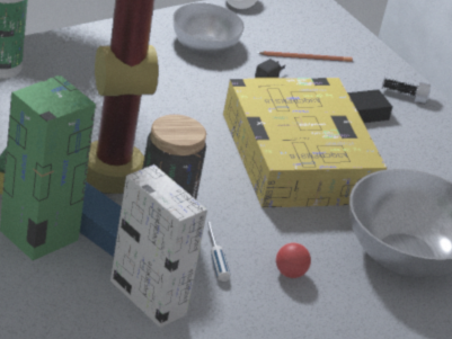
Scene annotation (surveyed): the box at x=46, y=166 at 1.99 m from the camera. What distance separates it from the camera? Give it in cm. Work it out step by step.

Depth = 199.0 cm (your figure)
Answer: 199.0 cm
